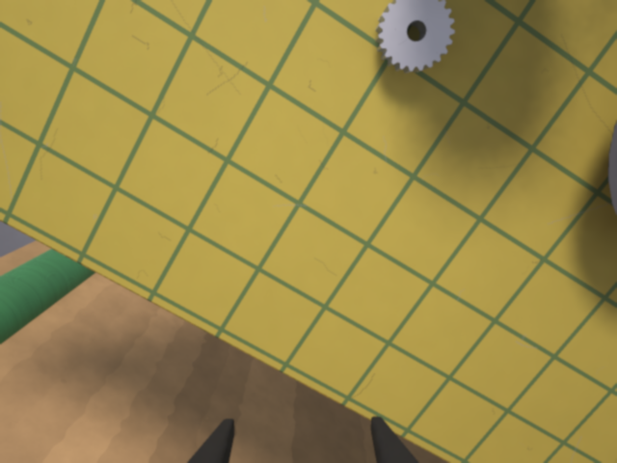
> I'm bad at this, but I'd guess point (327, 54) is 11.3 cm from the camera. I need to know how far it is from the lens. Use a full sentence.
The distance from the camera to point (327, 54) is 22.6 cm.
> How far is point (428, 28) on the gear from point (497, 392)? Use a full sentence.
Between point (428, 28) on the gear and point (497, 392), the distance is 21.7 cm.
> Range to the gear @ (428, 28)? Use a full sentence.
The depth of the gear @ (428, 28) is 21 cm.
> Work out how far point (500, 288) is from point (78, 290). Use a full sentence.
A straight line from point (500, 288) to point (78, 290) would be 69.6 cm long.
